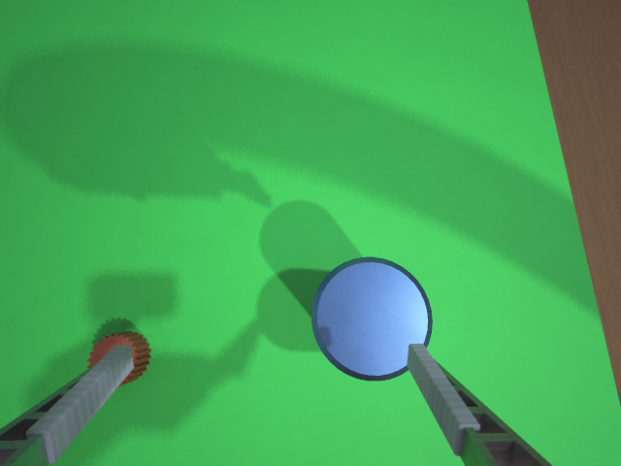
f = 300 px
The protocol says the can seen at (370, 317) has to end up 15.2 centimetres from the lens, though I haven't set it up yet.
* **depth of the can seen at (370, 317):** 18.3 centimetres
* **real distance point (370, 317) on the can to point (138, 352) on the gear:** 22 centimetres
